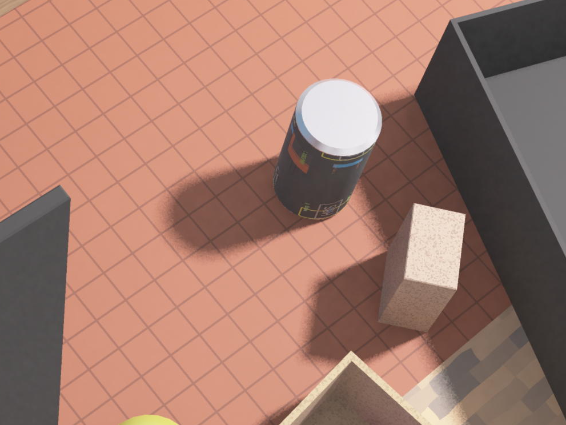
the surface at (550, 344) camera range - 112.6 cm.
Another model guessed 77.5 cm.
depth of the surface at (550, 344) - 112.6 cm.
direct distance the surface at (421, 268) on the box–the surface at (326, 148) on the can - 11.3 cm.
